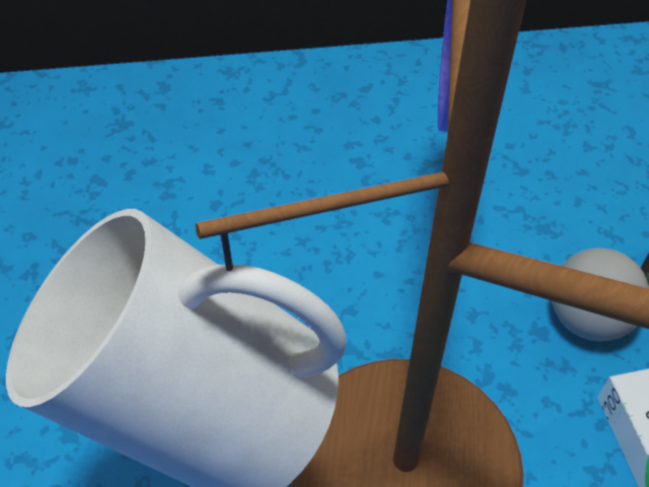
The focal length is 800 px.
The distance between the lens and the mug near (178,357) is 27.6 centimeters.
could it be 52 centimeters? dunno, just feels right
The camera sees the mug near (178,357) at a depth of 27.6 centimeters.
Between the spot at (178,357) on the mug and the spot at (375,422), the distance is 24.7 centimeters.
